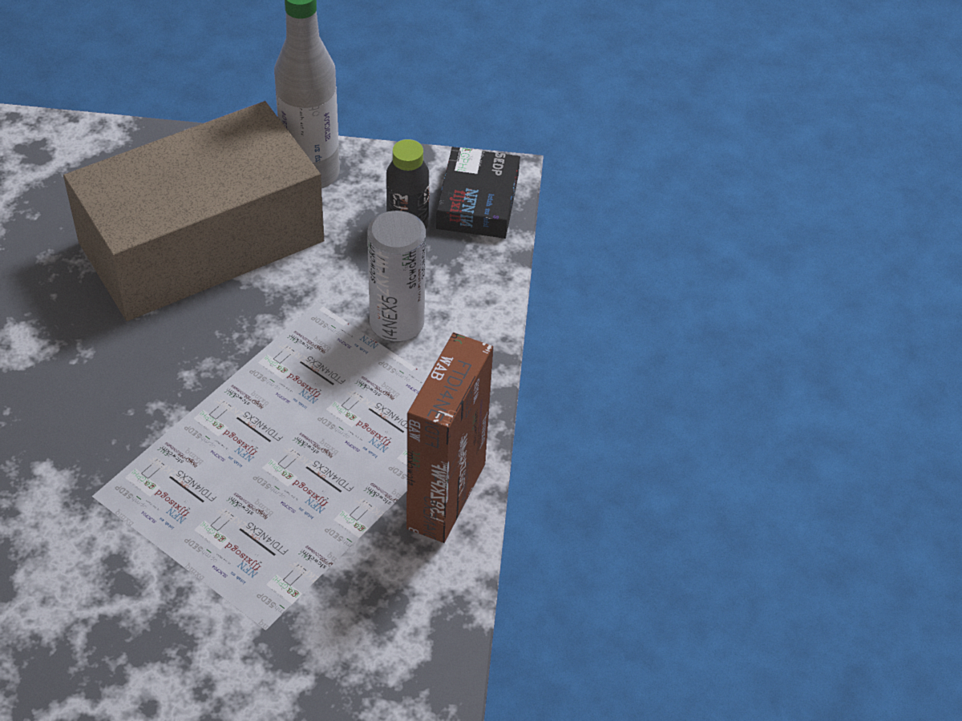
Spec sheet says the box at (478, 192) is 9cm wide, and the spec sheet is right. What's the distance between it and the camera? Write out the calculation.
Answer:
Real size = 9.0 cm (as stated)
Endpoints: (442, 187), (513, 197)
Apparent size = sqrt((513 - 442)^2 + (197 - 187)^2) = 72 px
Focal length: about 1630 px
Depth = focal length * real size / apparent size = 1630 * 9.0 / 72 = 203.8 cm
